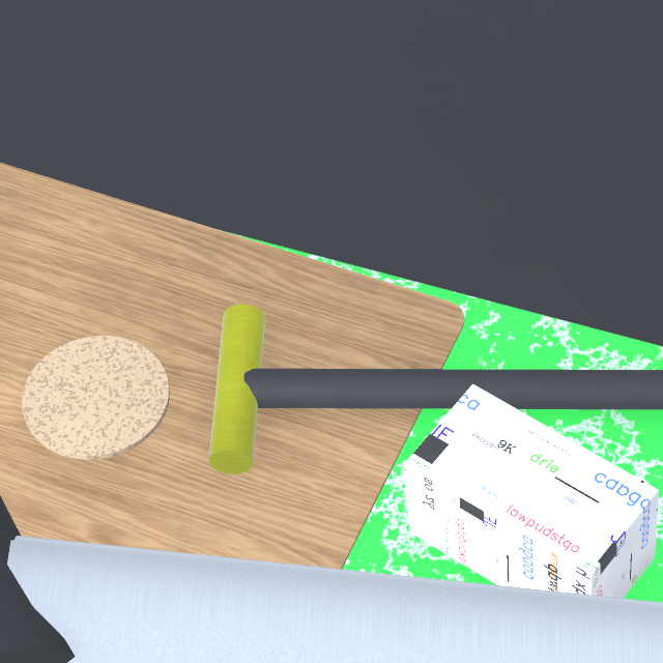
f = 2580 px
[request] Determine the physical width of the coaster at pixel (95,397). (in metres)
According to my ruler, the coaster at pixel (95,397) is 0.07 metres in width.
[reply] 0.07 metres
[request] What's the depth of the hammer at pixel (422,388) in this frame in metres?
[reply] The depth is 1.22 metres.
